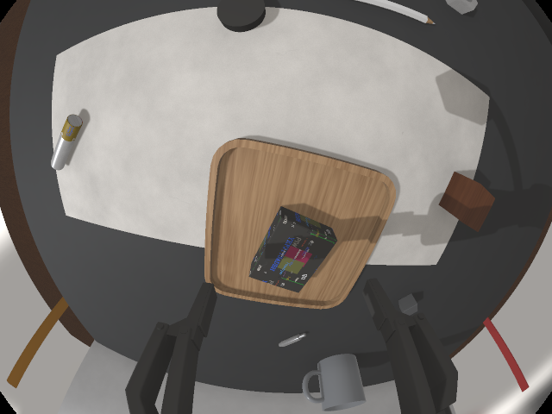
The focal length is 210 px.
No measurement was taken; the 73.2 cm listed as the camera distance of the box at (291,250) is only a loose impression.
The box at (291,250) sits 16.4 cm from the camera.
